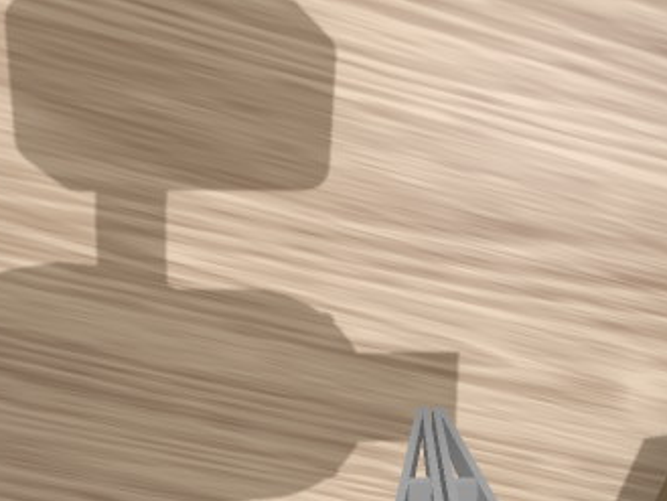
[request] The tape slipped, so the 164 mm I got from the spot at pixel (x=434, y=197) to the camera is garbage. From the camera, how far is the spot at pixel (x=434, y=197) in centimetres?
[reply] 13.1
